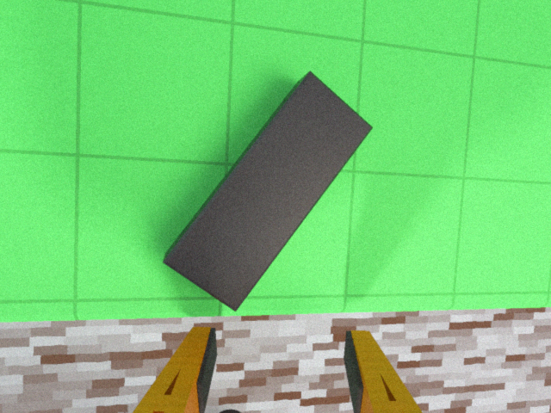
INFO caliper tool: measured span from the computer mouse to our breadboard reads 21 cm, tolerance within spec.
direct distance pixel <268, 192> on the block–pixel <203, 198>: 1.8 cm
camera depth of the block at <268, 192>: 8.4 cm
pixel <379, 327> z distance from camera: 91.5 cm
